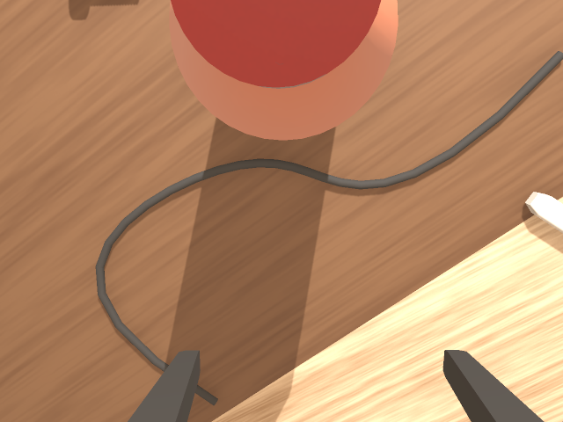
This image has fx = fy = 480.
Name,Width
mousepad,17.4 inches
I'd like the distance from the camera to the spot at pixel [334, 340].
10.1 inches
